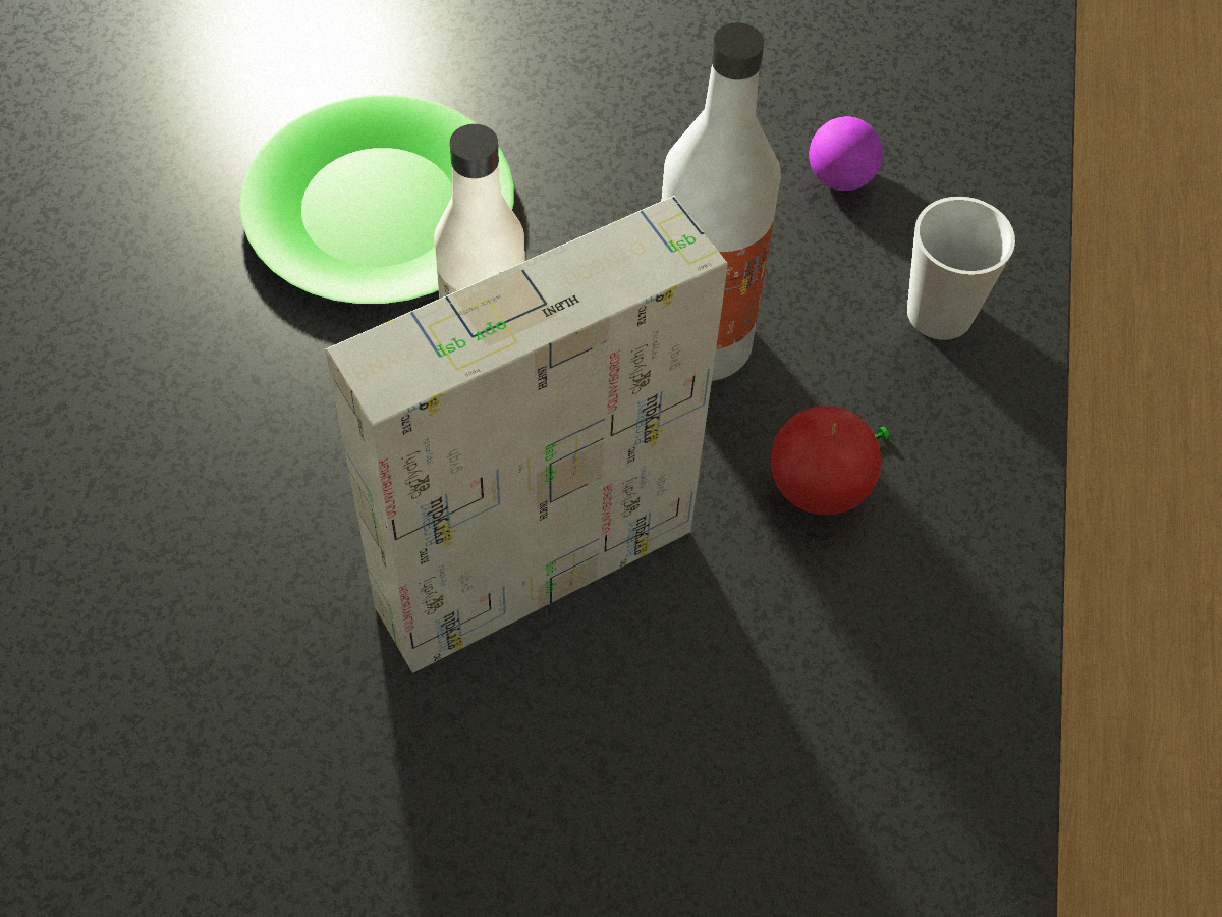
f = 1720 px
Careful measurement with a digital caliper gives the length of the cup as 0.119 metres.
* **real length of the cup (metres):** 0.119
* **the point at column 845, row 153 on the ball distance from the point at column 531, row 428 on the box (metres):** 0.539
